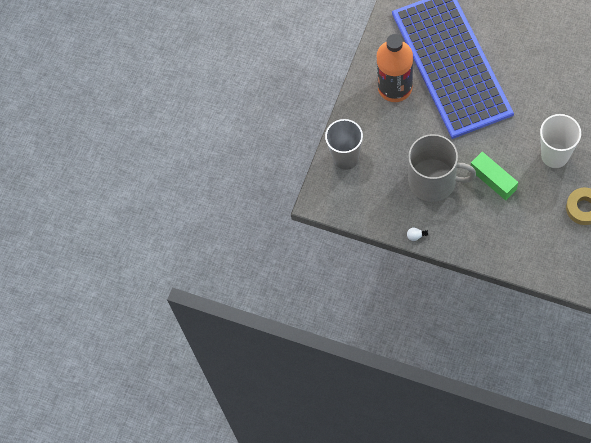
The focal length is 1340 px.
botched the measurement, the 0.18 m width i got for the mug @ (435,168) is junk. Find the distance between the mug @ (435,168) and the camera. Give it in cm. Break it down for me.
Physical size ≈ 10.6 cm
Opposite edges: (408, 183), (456, 152)
Apparent size = √((456 − 408)² + (183 − 152)²) = 57 px
Depth = focal length × physical size ÷ apparent size = 1340 × 10.6 ÷ 57 = 249.2 cm
